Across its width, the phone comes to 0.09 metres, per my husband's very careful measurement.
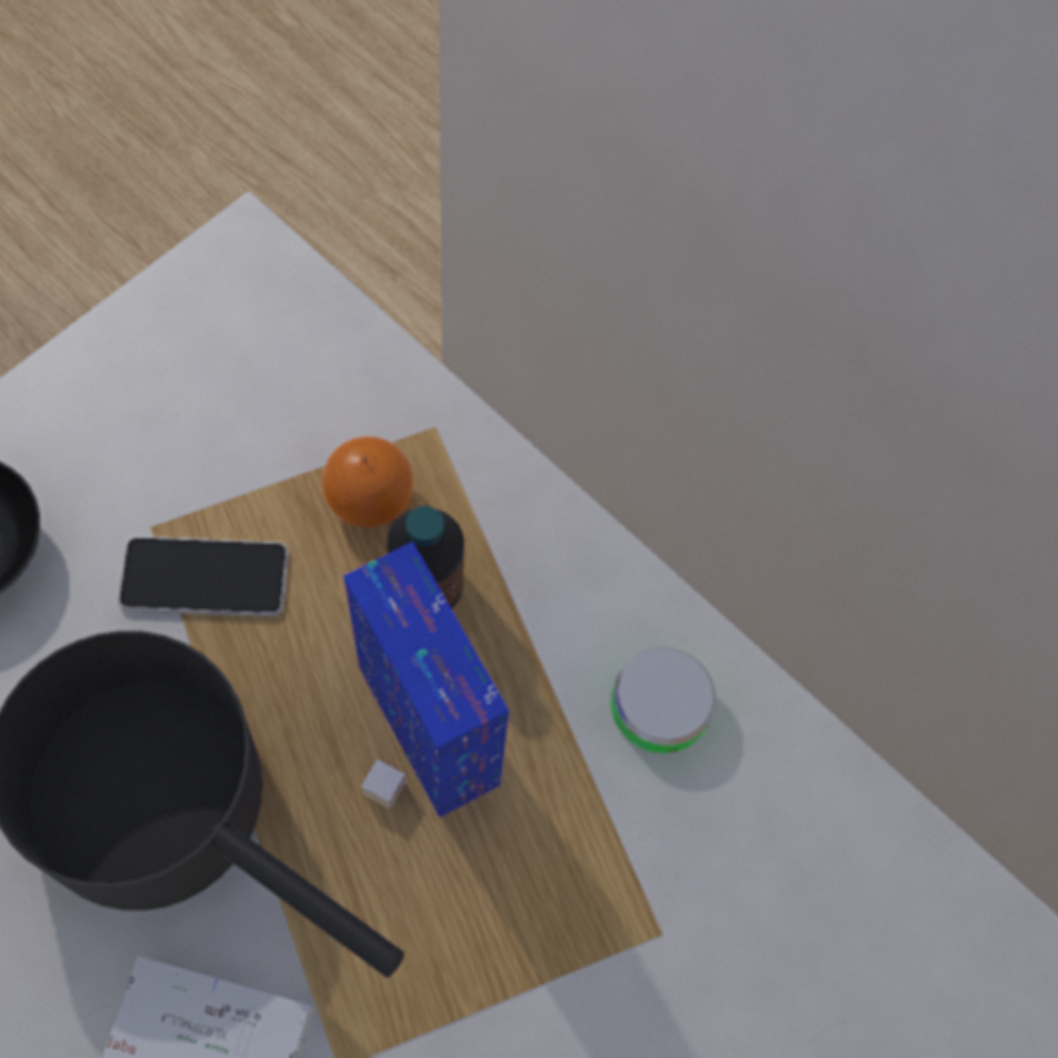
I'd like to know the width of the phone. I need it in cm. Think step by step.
Physical size ≈ 9.0 cm (your figure)
No estimate is needed, so the answer is 9.0 cm.
